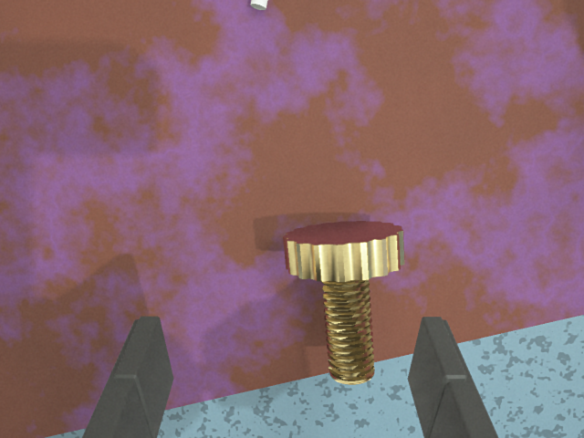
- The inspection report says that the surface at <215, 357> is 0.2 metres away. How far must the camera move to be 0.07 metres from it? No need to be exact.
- 0.13 metres
